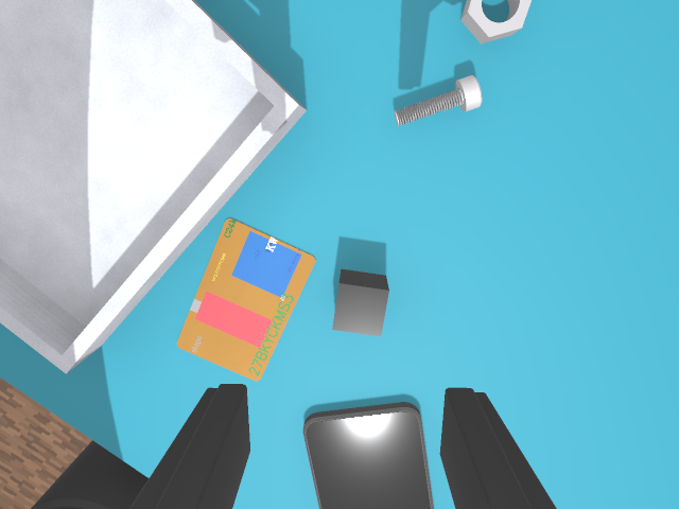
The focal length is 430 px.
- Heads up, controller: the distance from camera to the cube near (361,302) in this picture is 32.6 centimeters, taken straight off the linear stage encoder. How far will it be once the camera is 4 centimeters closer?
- That would be 28.6 centimeters.
